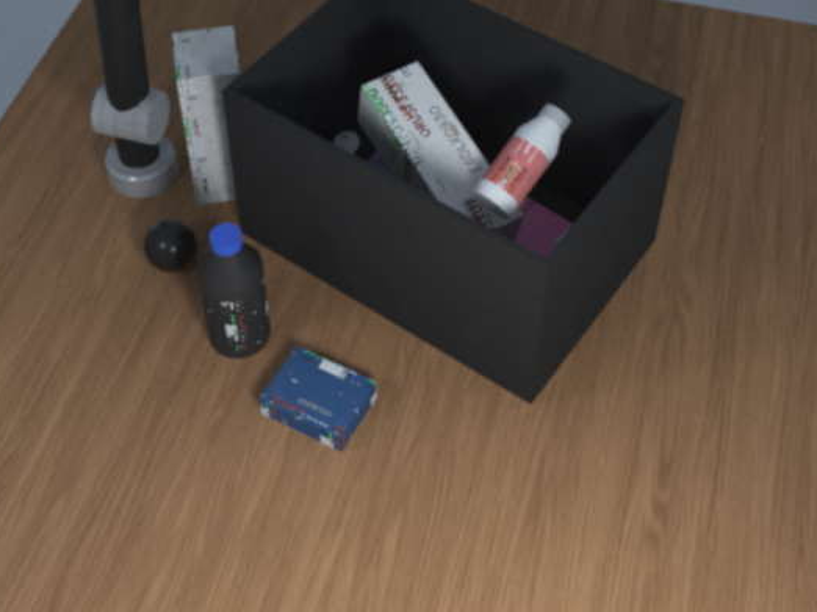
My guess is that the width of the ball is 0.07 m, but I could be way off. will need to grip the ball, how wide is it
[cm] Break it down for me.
Distance: about 140.1 cm
Edges: (144, 245), (196, 245)
Span in the image = 196 - 144 = 52 px
Focal length: about 1330 px
Physical span = distance * span in the image / focal length = 140.1 * 52 / 1330 = 5.5 cm
